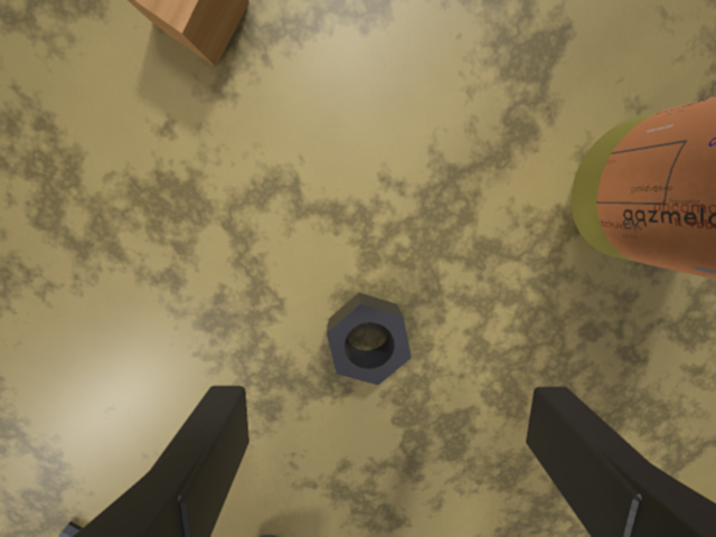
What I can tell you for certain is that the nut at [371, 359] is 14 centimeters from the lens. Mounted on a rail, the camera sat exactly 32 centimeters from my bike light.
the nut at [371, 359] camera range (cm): 14
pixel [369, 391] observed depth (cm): 15.4
